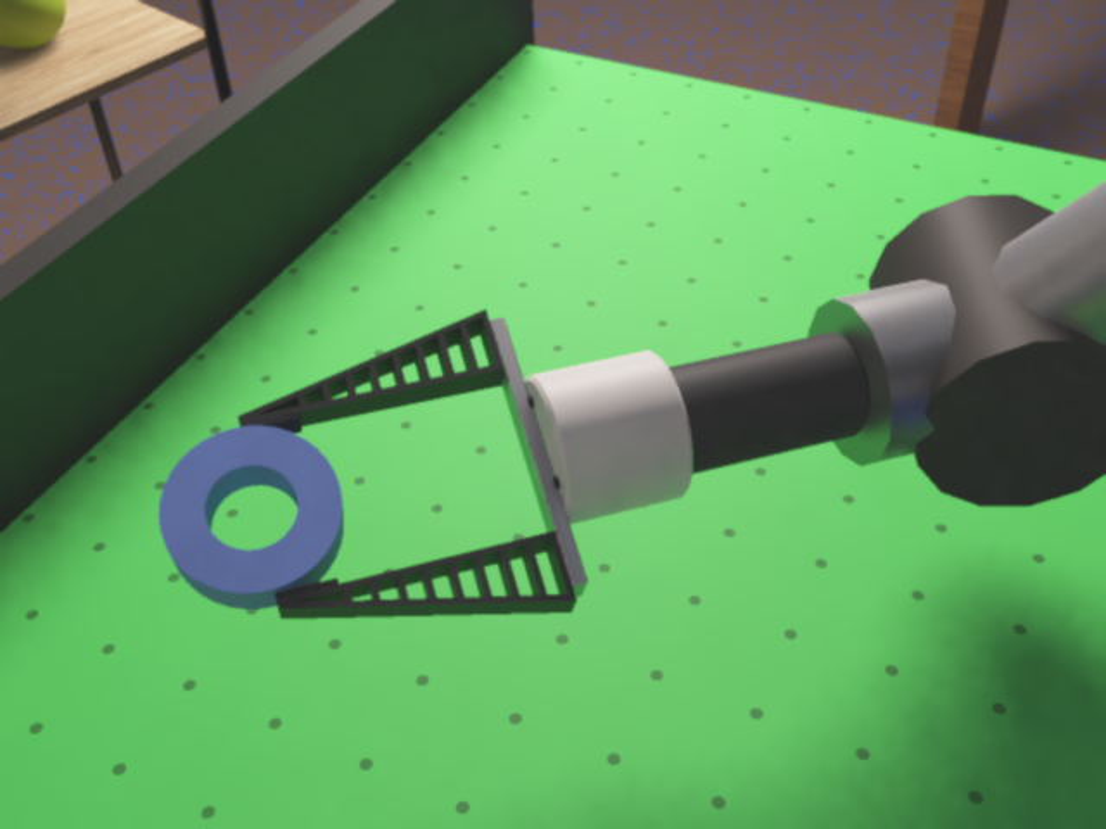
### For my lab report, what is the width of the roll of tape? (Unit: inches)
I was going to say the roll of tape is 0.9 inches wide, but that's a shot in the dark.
About 2.5 inches.

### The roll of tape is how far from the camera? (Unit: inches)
About 17.3 inches.

